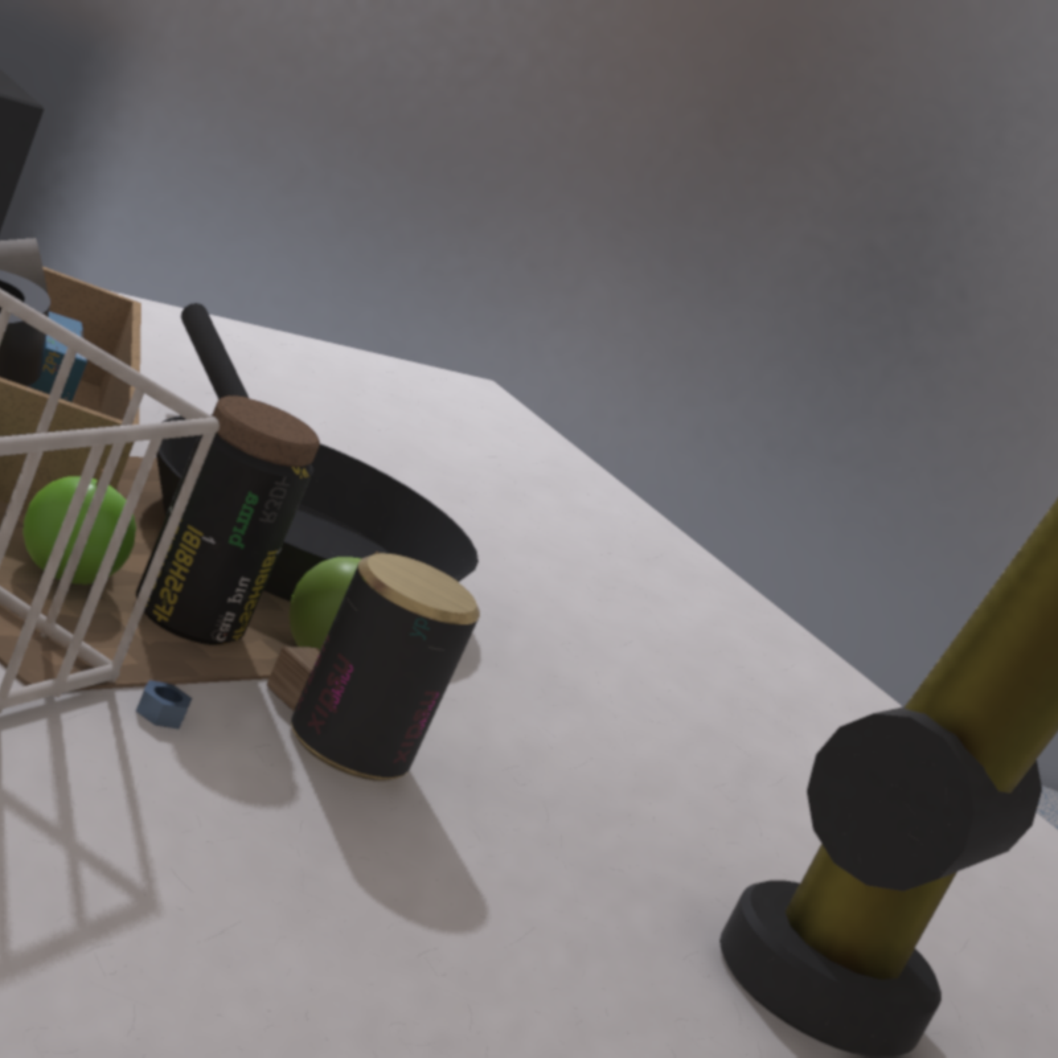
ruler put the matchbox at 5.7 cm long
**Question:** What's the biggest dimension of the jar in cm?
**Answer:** 14.6

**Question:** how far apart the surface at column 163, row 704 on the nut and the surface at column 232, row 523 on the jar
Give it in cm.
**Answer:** 13.5

